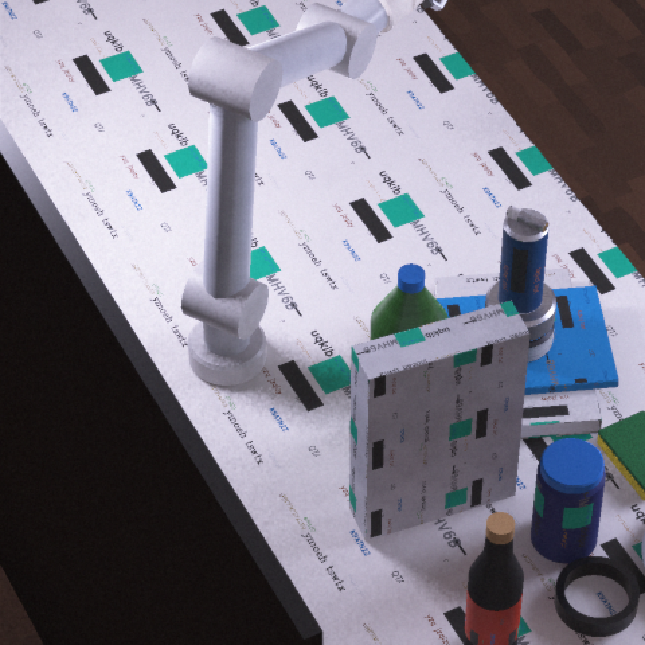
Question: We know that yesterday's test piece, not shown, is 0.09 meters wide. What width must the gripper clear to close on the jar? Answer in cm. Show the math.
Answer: Depth ≈ 282.7 cm
Endpoints: (534, 497), (601, 503)
Apparent span = √((601 − 534)² + (503 − 497)²) = 67 px
Focal length ≈ 2520 px
Real span = depth × apparent span / focal length = 282.7 × 67 / 2520 = 7.5 cm
